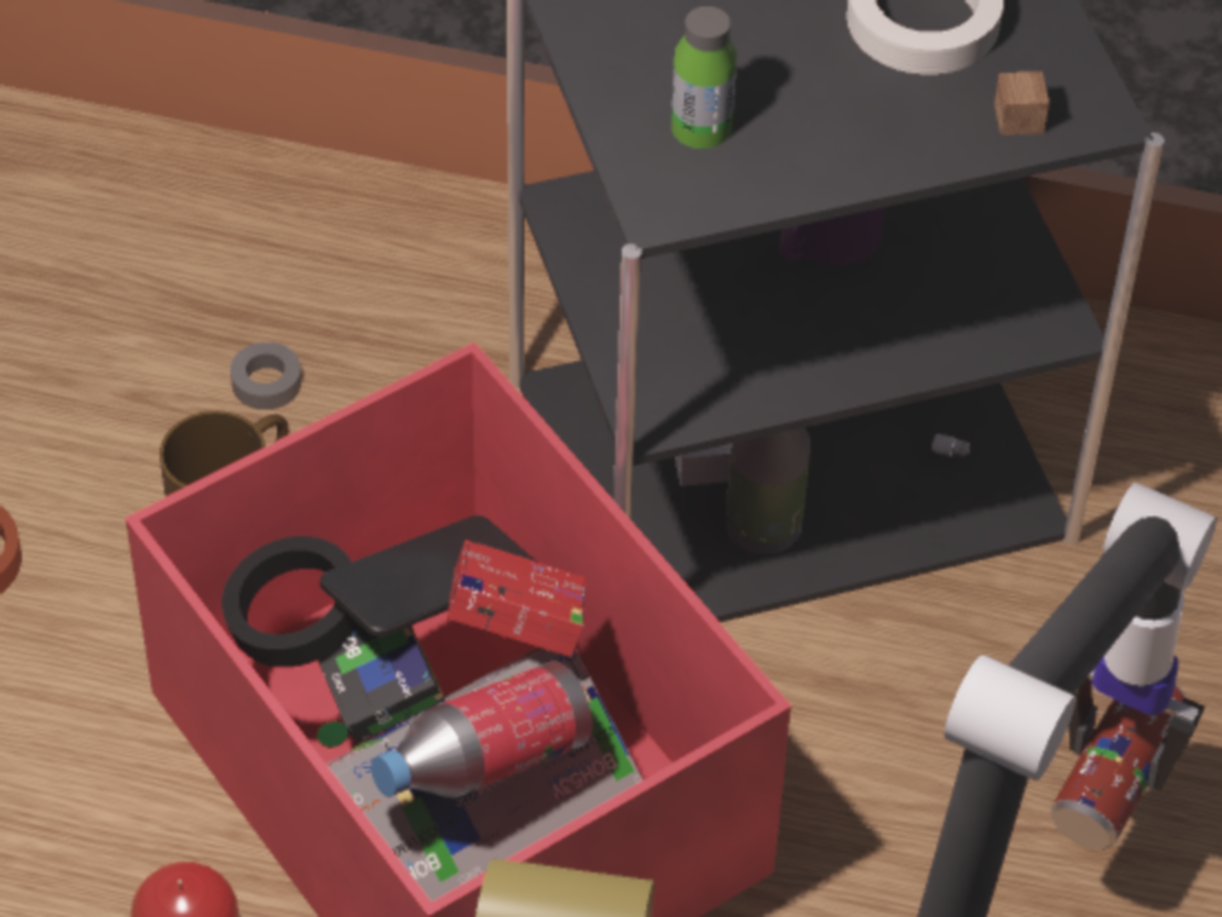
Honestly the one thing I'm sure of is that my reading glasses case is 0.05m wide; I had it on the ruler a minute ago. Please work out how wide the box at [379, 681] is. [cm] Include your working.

Depth ≈ 246.2 cm
Opposite edges: (333, 696), (423, 653)
Size in the image = √((423 - 333)² + (696 - 653)²) = 100 px
Focal length ≈ 3390 px
Actual size = depth × size in the image / focal length = 246.2 × 100 / 3390 = 7.3 cm
